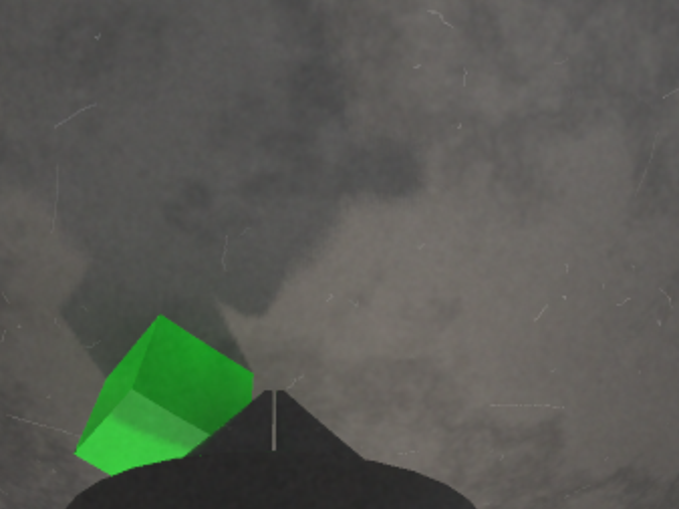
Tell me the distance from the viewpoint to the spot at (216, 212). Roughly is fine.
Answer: Approx. 5 inches.
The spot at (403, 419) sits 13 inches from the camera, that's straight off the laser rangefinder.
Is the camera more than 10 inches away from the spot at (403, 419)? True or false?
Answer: True.
